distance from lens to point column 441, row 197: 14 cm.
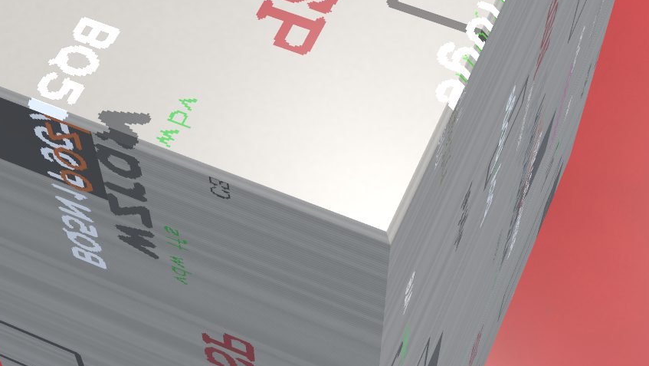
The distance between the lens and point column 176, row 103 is 13 cm.
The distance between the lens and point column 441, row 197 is 14 cm.
